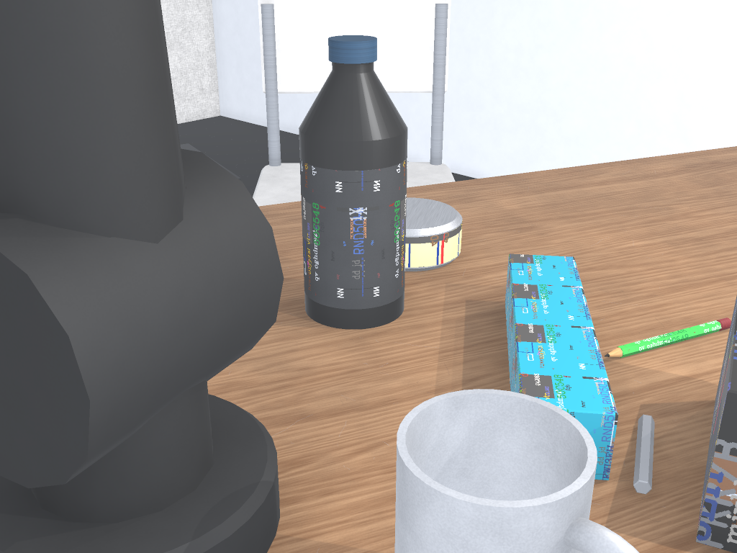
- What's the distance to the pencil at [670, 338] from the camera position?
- around 50.9 centimetres
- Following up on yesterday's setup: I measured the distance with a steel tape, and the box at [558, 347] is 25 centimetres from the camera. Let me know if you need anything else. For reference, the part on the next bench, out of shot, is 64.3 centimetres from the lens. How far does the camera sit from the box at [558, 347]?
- 25 centimetres
